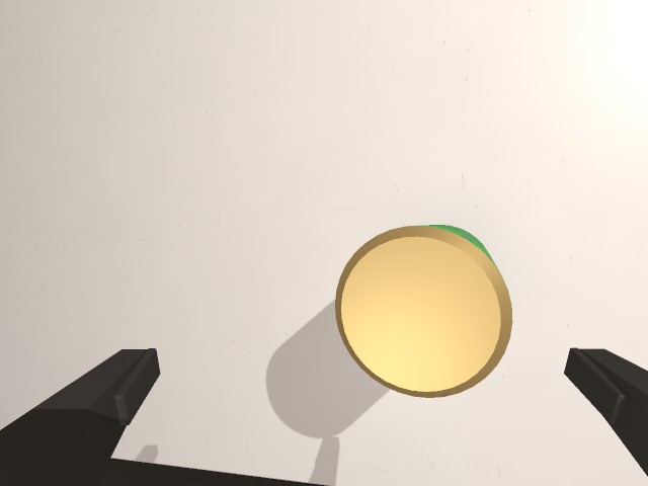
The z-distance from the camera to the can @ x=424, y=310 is 14 cm.
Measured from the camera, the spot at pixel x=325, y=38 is 27.6 cm away.
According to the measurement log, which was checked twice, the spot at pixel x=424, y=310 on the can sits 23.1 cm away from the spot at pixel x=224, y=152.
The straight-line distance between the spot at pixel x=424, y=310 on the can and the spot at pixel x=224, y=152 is 23.1 cm.
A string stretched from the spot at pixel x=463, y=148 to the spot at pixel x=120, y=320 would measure 33.4 cm.
